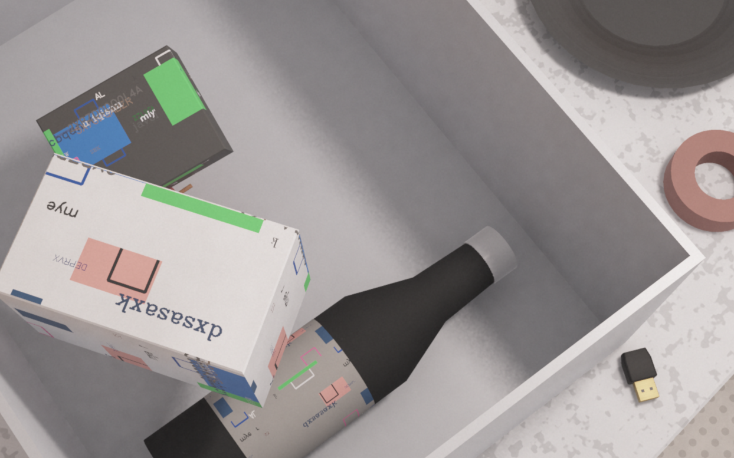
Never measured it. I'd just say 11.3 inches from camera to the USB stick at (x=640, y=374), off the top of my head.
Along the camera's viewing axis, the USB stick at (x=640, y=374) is 26.9 inches out.
